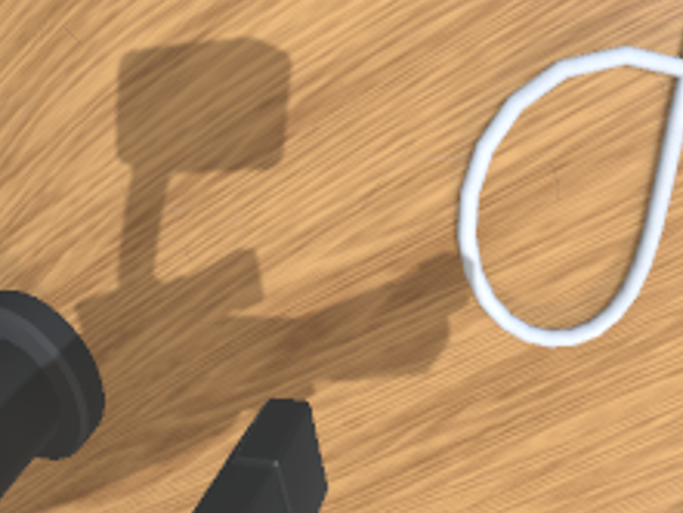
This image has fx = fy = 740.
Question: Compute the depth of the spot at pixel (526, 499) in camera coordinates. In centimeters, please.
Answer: Its depth is about 31.7 centimetres.

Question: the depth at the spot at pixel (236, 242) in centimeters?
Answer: Around 30.3 centimetres.

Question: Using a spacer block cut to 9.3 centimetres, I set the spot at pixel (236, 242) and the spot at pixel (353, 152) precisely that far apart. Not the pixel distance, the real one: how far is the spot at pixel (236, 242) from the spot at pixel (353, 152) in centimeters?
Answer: 9.3 centimetres

